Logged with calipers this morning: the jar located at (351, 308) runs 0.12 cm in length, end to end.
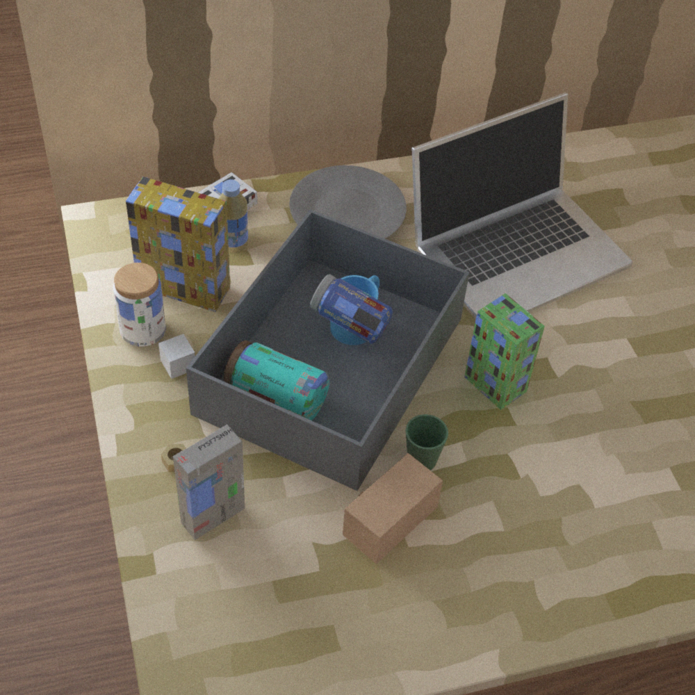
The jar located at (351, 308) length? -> About 0.12 metres, going by the photo. Is 0.12 cm a typo?
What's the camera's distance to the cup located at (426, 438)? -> 1.84 metres.
